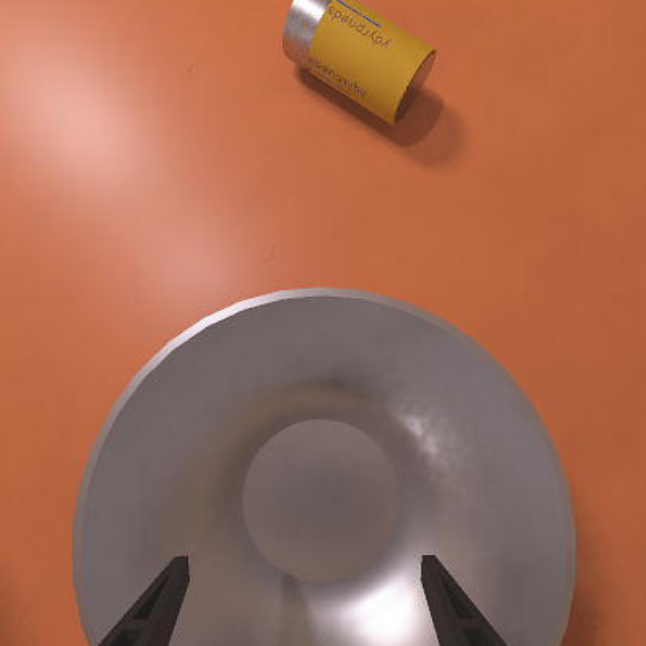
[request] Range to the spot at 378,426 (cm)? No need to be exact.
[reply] 18 cm.
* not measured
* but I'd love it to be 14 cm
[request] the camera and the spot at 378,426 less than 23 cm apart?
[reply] Yes.
